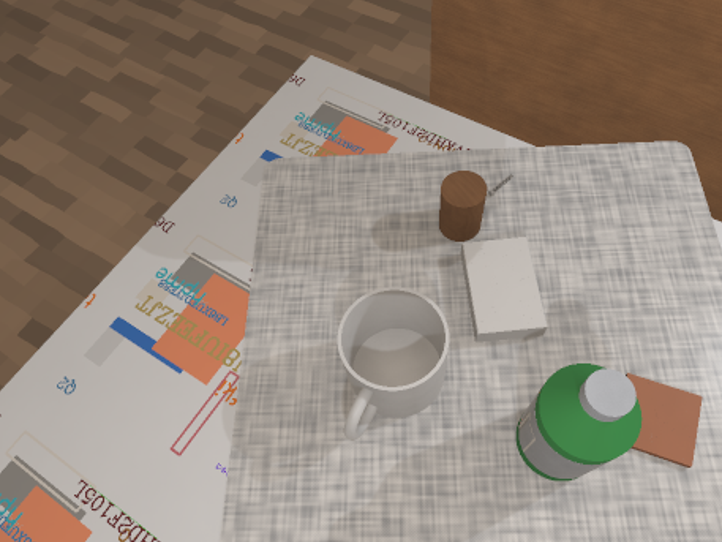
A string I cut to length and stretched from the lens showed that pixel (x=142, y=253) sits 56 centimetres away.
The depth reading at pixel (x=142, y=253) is 56 centimetres.
